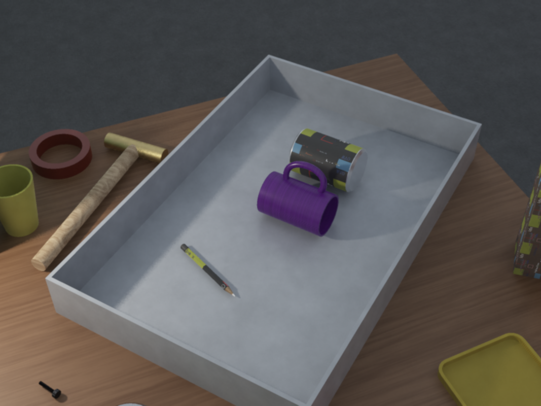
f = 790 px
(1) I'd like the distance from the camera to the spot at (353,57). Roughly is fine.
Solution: Roughly 105 inches.
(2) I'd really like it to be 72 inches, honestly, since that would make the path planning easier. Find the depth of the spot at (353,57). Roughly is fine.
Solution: Roughly 105 inches.
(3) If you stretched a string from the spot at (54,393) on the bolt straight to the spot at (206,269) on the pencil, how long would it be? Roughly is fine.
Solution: Roughly 11 inches.
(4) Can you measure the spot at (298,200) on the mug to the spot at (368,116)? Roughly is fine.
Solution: Roughly 11 inches.
